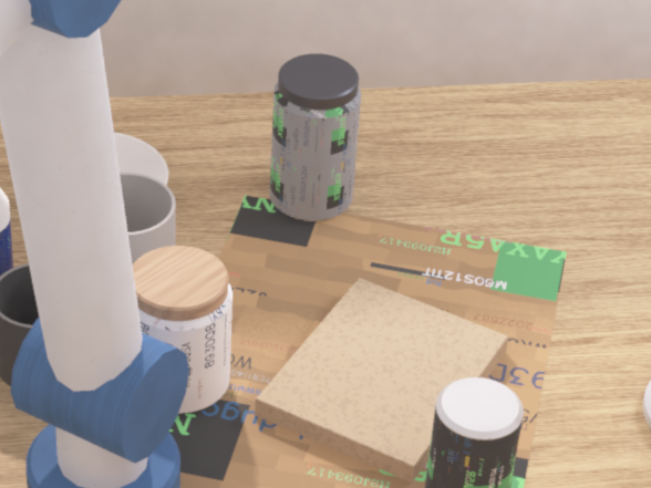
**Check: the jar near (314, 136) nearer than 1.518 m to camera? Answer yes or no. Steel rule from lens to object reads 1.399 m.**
yes

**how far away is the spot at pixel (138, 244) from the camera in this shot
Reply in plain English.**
1.326 m from the camera.

